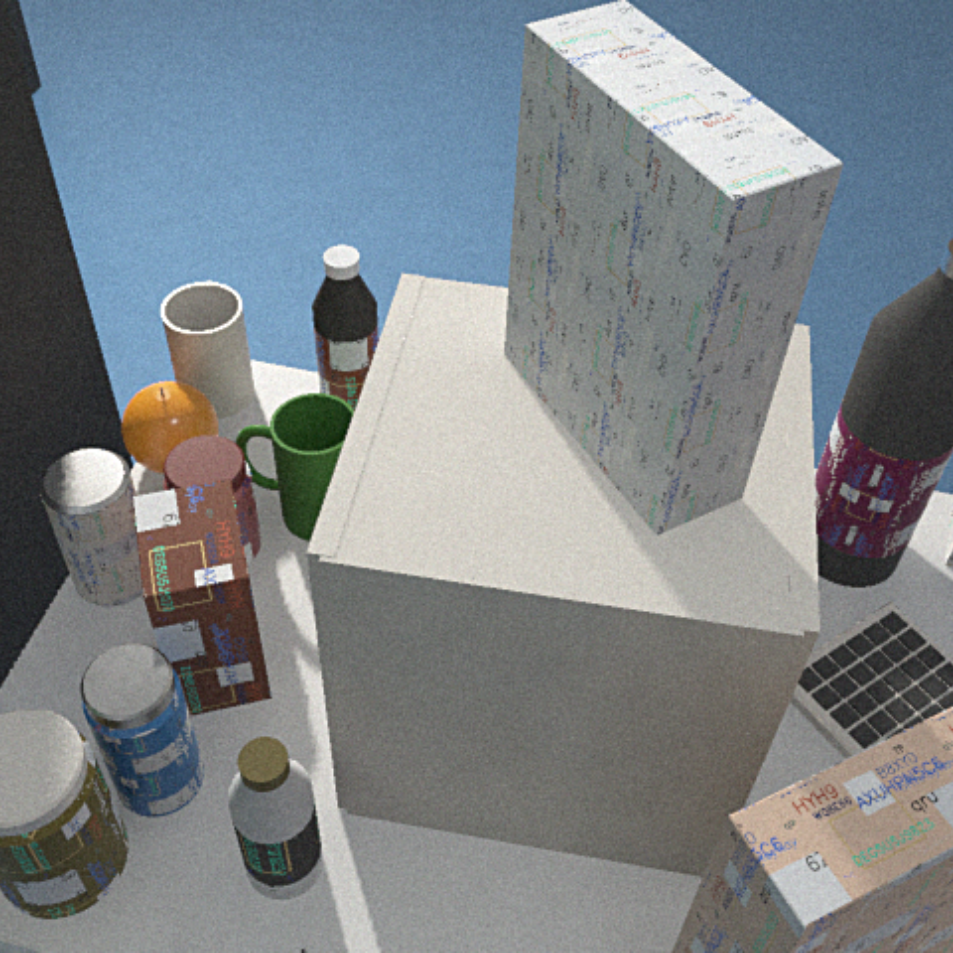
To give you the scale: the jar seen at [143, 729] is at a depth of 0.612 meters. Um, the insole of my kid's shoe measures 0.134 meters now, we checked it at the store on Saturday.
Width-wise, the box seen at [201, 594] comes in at 0.057 meters.
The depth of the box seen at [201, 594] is 0.643 meters.
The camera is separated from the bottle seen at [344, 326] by 0.824 meters.
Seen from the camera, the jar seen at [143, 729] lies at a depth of 0.612 meters.
